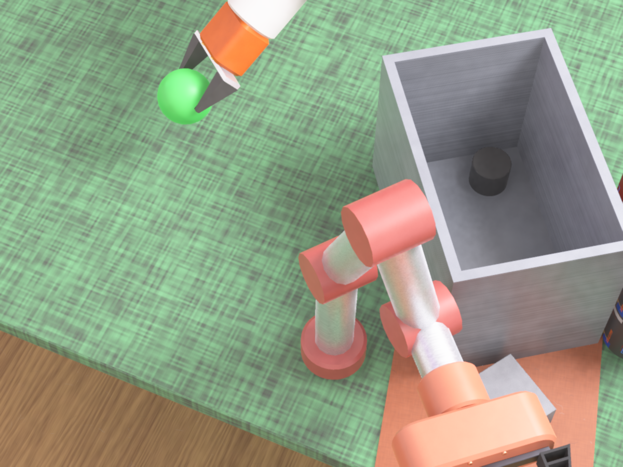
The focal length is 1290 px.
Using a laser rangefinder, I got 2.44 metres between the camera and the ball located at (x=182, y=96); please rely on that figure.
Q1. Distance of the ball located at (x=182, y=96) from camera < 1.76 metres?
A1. No

